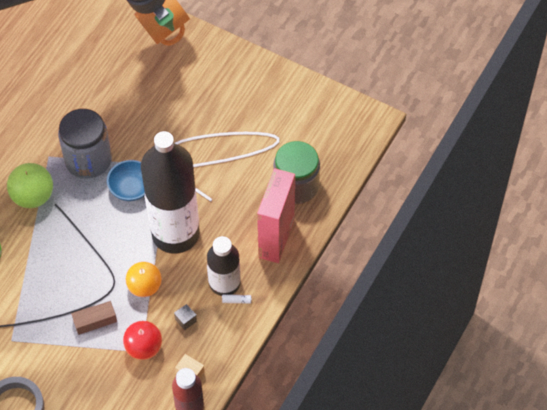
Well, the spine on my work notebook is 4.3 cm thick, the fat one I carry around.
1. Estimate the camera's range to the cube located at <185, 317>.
254 cm
